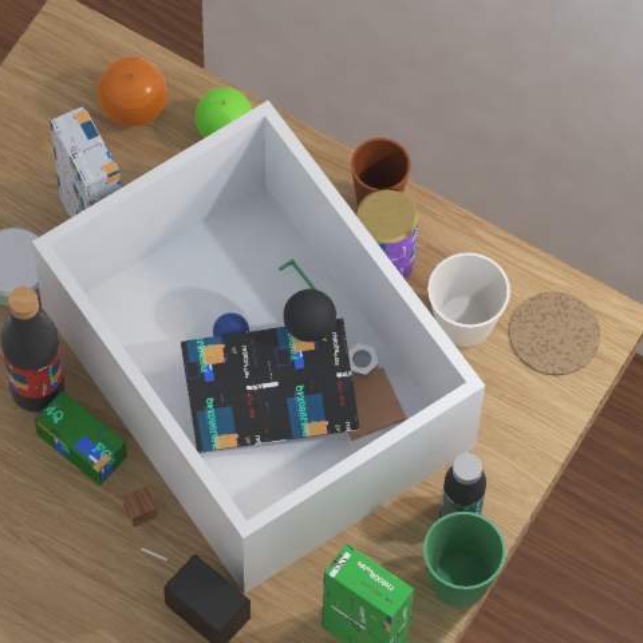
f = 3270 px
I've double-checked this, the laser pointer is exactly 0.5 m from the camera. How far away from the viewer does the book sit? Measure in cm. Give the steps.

Real span ≈ 17.5 cm
Edges: (189, 397), (351, 373)
Span in pixels = sqrt((351 - 189)^2 + (397 - 373)^2) = 164 px
Distance from the camera = focal length * real span / span in pixels = 3270 * 17.5 / 164 = 348.9 cm
